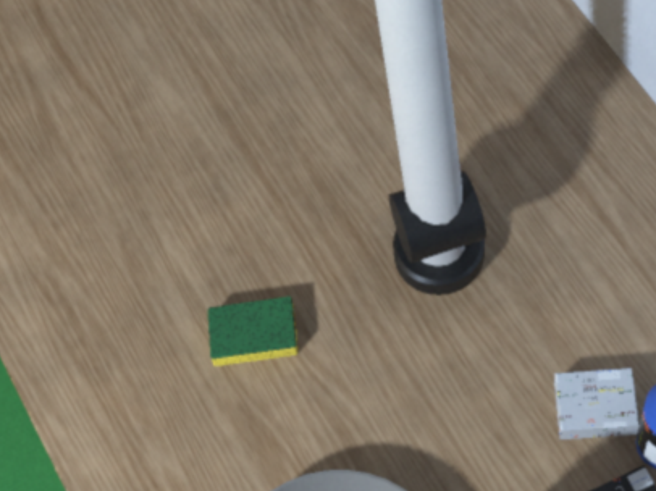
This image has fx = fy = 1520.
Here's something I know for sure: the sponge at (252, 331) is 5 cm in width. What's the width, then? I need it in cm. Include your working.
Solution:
Real size ~ 5.0 cm (from the question)
There's nothing to calculate: the width is 5.0 cm.
